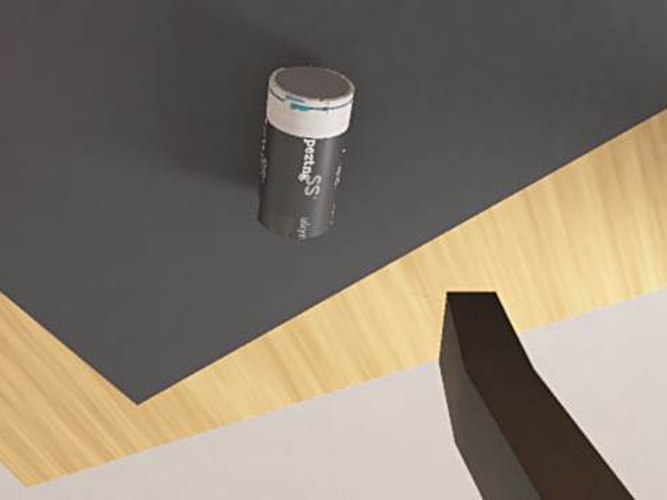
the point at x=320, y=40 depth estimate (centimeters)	25.6
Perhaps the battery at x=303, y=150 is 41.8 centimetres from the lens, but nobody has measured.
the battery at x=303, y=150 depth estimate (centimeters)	24.9
